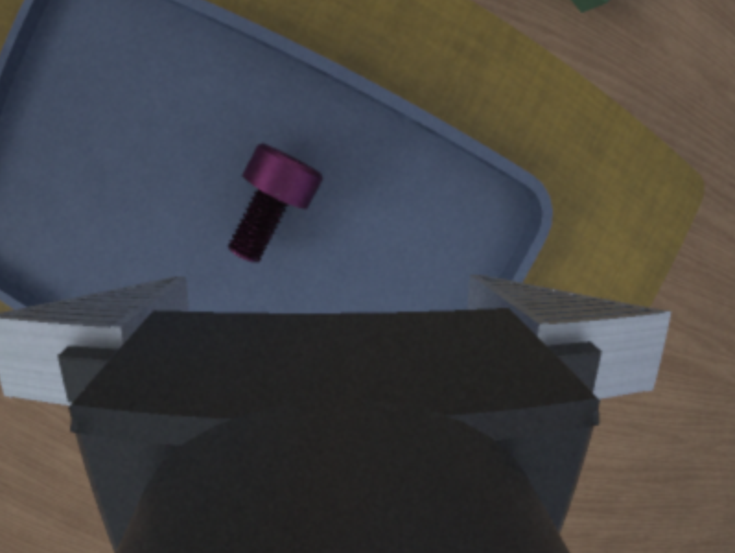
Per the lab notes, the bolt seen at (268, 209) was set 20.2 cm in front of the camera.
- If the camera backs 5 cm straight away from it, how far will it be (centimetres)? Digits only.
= 25.2
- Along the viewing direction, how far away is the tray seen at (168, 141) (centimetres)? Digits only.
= 21.1
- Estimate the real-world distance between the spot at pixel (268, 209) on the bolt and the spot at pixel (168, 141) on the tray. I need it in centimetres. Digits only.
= 6.3
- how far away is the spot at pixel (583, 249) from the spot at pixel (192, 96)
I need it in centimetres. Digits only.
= 22
